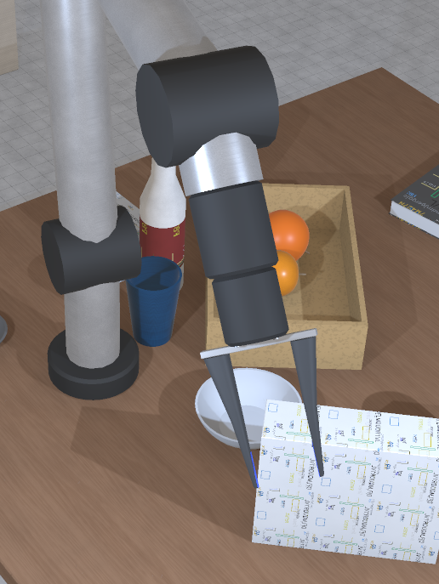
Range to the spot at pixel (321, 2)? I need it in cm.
That's 451 cm.

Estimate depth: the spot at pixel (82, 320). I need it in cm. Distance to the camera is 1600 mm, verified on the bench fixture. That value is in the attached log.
The camera is 160 cm from the spot at pixel (82, 320).

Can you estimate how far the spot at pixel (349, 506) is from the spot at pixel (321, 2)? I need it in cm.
It comes to 321 cm.

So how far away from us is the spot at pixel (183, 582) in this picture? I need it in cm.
Depth: 145 cm.

